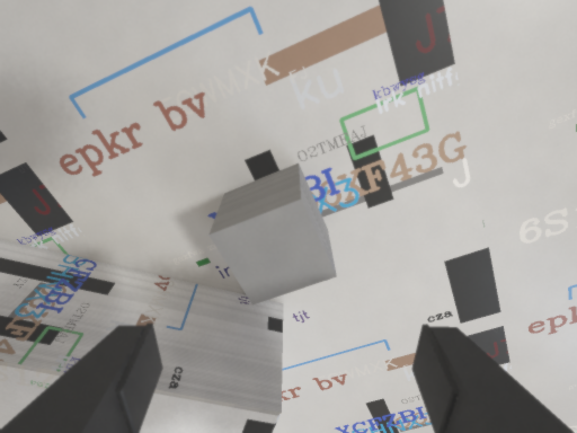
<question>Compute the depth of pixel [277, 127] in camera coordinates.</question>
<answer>Its depth is about 0.126 metres.</answer>
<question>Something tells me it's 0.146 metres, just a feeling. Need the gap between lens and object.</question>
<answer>The camera is 0.126 metres from pixel [277, 127].</answer>
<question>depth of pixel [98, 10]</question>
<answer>Roughly 0.109 metres from the viewpoint.</answer>
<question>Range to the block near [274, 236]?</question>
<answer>It's about 0.111 metres away.</answer>
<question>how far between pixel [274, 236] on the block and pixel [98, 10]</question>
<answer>Straight line: 0.086 metres.</answer>
